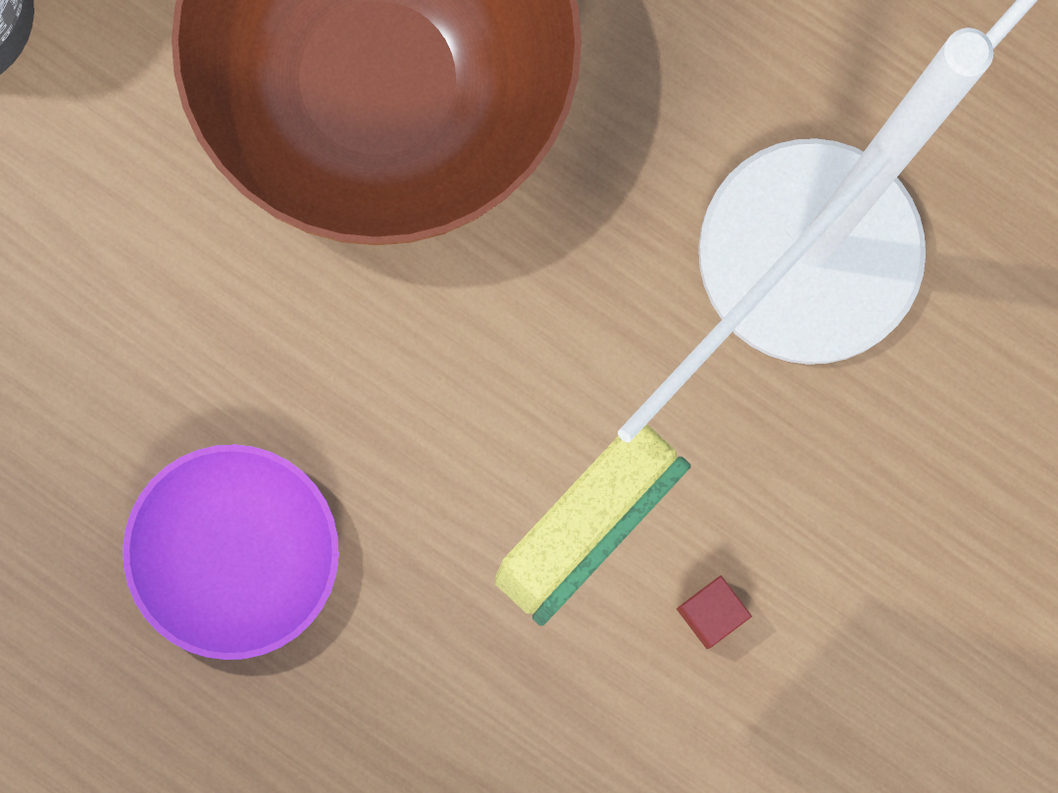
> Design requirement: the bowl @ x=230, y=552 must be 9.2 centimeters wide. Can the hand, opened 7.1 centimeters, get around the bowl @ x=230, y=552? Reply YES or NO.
NO
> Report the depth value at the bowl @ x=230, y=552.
around 142.3 centimeters
